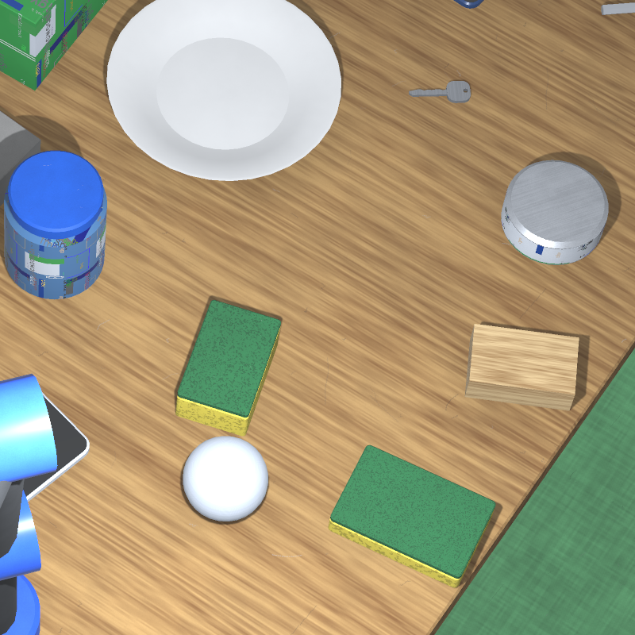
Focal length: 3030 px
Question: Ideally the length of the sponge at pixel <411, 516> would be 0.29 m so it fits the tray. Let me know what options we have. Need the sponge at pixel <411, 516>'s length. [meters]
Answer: 0.11 m end to end.

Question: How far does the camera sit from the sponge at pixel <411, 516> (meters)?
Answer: The camera is 2.36 m from the sponge at pixel <411, 516>.

